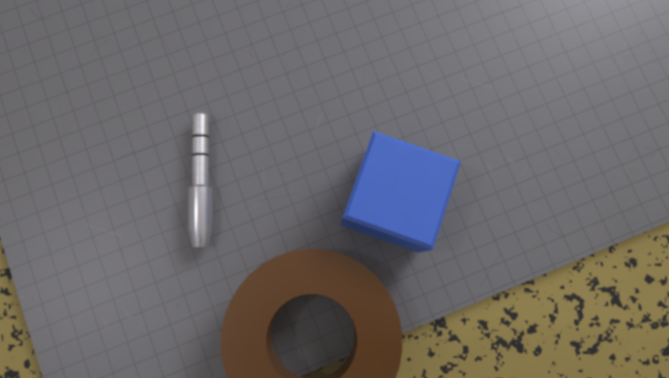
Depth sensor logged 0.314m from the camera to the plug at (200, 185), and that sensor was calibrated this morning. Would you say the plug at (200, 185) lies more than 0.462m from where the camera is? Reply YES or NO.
NO
